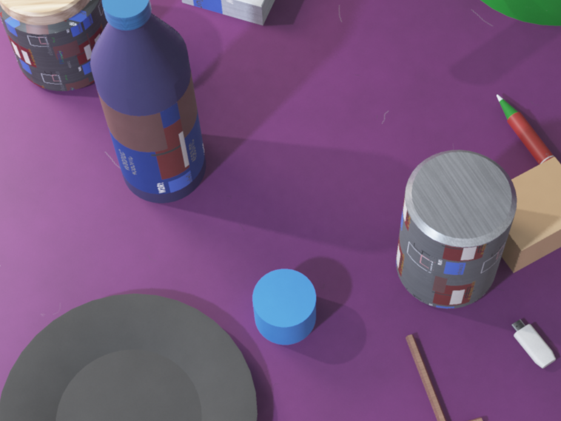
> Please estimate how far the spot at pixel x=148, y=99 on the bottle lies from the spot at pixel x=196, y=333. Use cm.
About 17.7 centimetres
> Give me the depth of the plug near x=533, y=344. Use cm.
About 83.3 centimetres
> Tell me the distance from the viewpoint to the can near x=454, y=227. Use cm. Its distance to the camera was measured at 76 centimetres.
76 centimetres
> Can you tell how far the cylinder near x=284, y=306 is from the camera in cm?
About 81.9 centimetres
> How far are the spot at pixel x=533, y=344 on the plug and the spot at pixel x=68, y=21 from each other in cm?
About 41.9 centimetres
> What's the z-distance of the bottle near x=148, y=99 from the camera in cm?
About 77.3 centimetres
